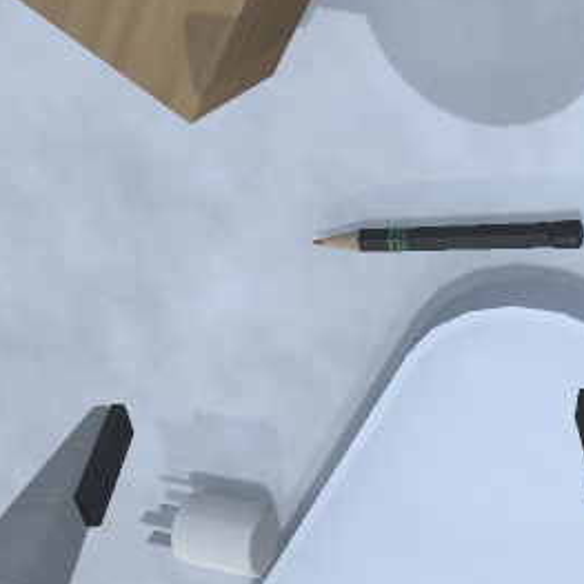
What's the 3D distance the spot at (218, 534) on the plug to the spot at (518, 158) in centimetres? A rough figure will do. 21
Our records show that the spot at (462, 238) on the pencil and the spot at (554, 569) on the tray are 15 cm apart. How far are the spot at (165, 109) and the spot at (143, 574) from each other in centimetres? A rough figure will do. 27
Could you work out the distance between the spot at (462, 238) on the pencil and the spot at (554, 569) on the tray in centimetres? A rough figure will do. 15
